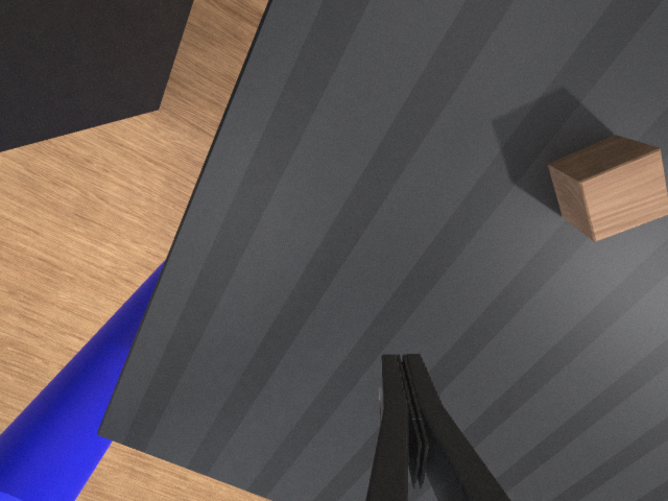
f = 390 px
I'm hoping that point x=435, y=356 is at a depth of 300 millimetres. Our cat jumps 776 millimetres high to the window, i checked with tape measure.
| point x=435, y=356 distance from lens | 245 millimetres |
